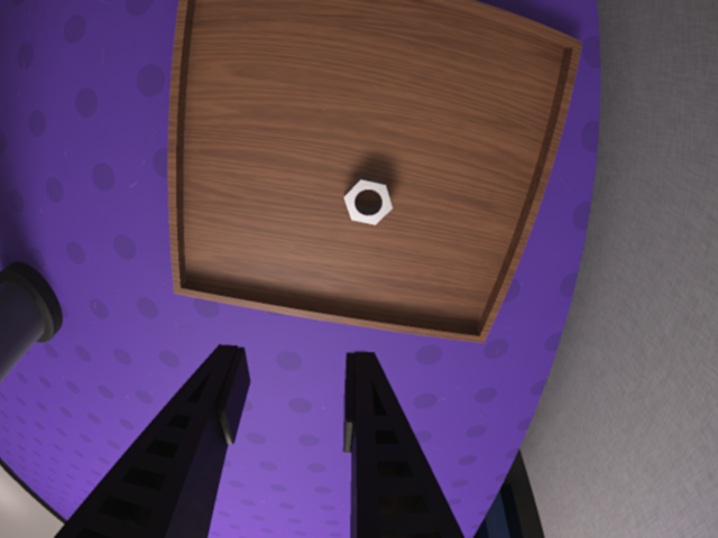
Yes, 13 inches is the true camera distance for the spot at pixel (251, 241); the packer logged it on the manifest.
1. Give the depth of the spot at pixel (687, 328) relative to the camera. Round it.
~23 inches
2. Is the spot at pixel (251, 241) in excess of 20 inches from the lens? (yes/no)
no
